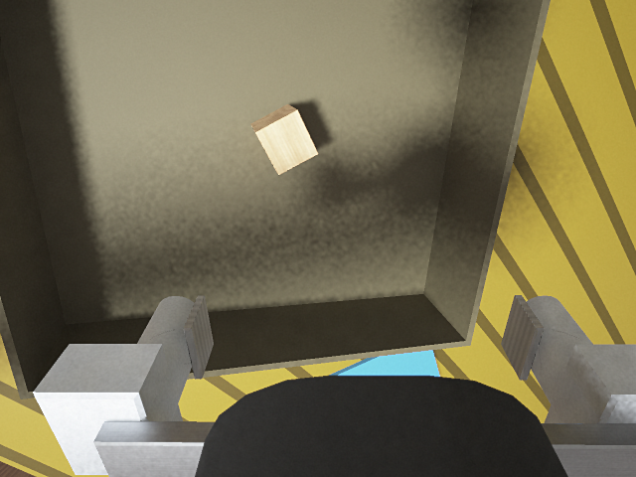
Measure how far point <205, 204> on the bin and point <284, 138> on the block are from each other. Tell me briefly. It comes to 8.1 cm.
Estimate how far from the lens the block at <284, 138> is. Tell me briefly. About 24.7 cm.
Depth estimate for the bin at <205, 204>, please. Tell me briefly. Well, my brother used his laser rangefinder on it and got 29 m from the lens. It looks closer to 28.9 cm, so I'd double-check that 29 m.
